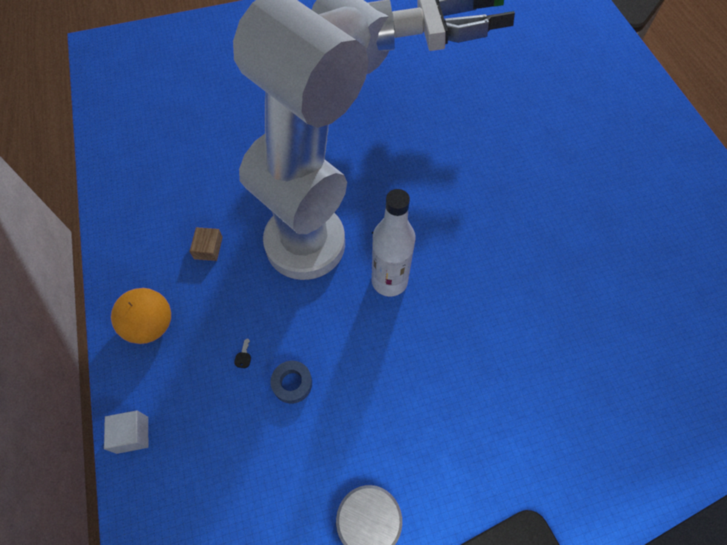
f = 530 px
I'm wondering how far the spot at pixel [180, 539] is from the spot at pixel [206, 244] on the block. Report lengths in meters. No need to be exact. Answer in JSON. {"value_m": 0.43}
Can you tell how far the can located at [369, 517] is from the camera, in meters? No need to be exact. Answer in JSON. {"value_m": 0.68}
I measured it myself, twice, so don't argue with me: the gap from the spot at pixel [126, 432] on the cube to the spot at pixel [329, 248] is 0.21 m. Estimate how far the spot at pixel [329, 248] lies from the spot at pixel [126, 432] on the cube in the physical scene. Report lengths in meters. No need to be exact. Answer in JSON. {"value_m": 0.21}
